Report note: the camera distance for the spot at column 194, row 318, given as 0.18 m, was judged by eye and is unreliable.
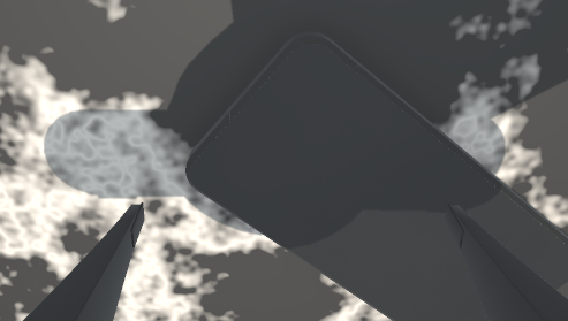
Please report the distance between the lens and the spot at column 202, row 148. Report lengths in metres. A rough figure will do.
0.19
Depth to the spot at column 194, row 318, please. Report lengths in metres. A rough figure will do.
0.24
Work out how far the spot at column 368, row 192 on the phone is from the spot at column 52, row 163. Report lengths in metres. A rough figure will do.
0.12
